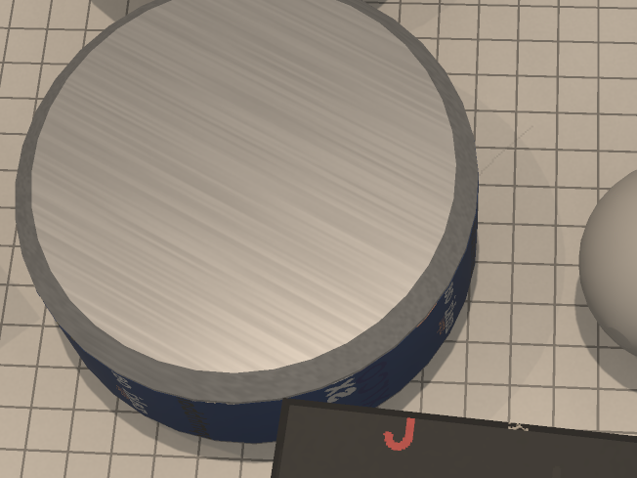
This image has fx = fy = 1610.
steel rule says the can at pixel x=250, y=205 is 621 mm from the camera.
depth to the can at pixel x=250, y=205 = 621 mm
